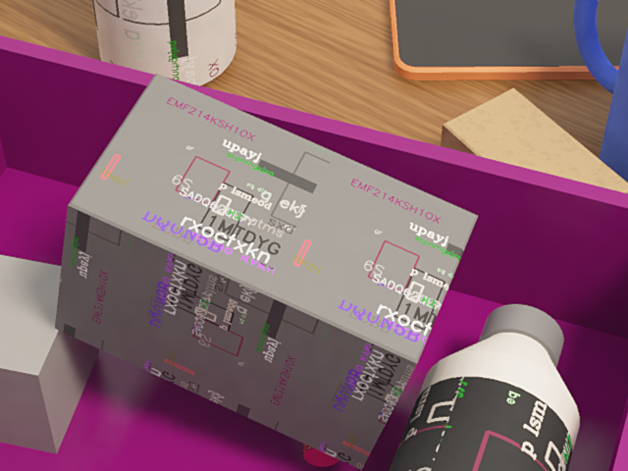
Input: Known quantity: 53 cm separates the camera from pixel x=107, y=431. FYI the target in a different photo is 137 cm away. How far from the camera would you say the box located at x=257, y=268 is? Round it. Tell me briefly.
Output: 44 cm.
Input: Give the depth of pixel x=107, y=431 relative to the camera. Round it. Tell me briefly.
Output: 53 cm, going by the figure you gave.
